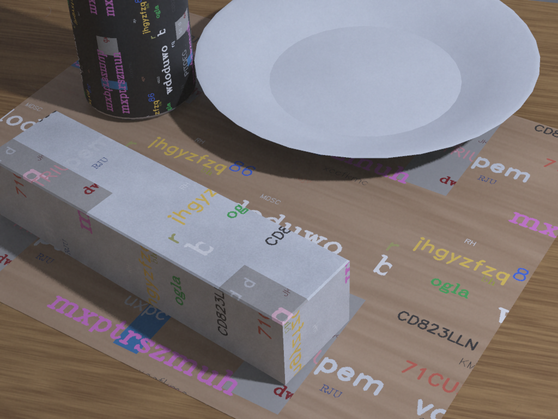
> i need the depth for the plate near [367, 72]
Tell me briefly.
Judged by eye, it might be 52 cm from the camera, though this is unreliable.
Roughly 65.1 cm from the viewpoint.
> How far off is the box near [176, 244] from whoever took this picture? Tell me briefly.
49.2 cm from the camera.
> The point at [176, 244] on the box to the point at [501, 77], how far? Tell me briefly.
Approximately 23.7 cm.
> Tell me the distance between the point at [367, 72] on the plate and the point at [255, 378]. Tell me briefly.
Around 23.7 cm.
